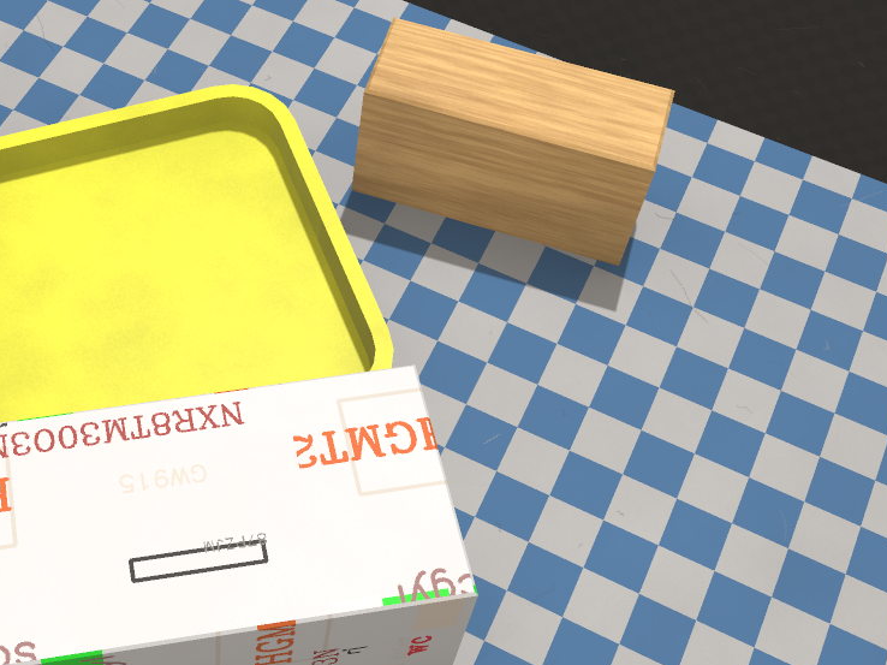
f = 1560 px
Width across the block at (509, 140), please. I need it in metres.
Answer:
0.062 metres or so.
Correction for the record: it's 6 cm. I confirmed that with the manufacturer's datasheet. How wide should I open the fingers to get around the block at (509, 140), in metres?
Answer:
0.06 metres
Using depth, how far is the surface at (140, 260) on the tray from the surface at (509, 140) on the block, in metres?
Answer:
0.125 metres
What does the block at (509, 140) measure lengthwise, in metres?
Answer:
It's 0.091 metres long.
